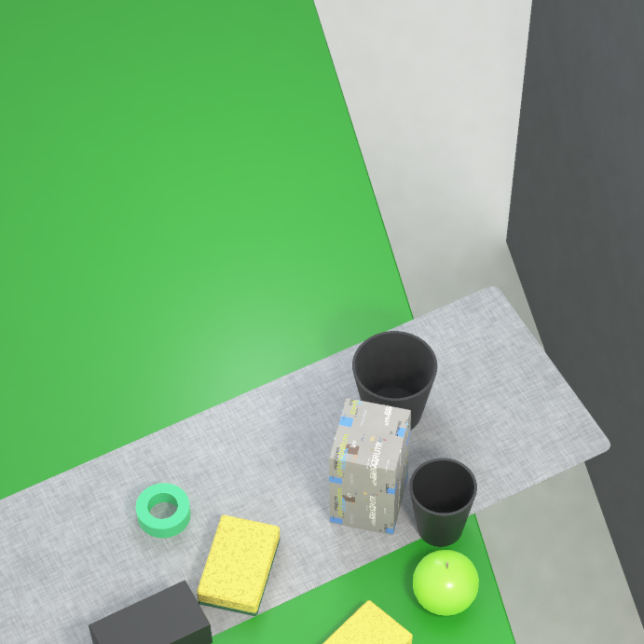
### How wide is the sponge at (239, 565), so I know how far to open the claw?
I'd put it at 0.2 feet.

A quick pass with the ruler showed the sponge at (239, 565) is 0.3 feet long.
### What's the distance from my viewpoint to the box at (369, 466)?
The depth is 5.8 feet.

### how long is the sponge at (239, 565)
Using the given value, 0.3 feet.

